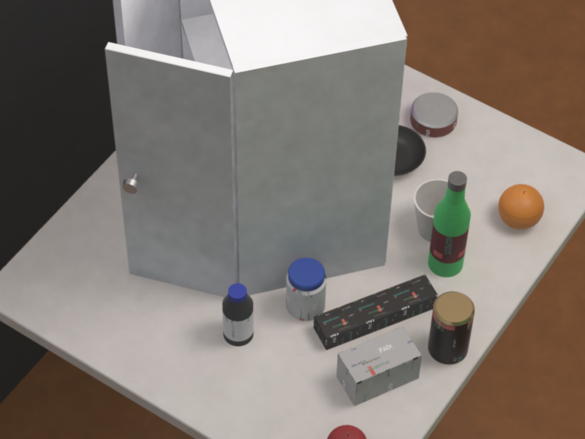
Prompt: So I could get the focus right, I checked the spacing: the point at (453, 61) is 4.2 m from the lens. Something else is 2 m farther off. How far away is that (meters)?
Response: 6.2 m

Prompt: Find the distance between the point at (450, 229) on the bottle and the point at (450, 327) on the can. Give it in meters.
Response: 0.2 m

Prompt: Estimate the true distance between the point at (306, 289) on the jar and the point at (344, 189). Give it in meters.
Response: 0.2 m

